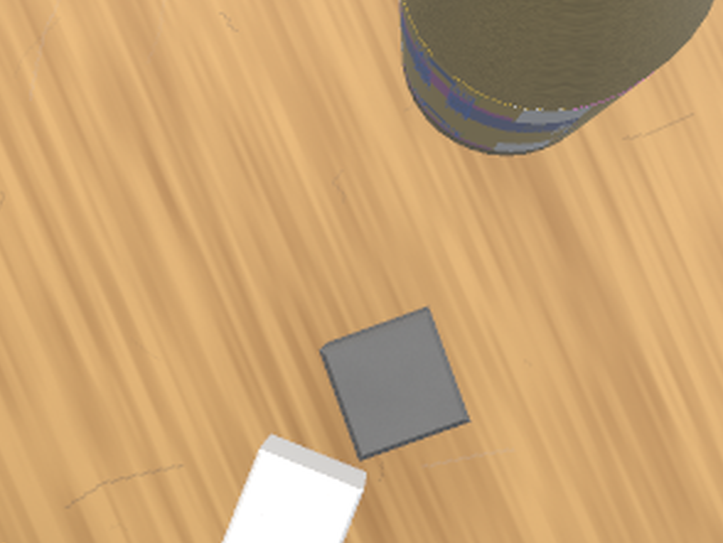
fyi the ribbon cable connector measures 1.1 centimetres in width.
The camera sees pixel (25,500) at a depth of 35.2 centimetres.
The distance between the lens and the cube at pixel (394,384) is 31.7 centimetres.
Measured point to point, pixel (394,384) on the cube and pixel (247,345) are 5.2 centimetres apart.
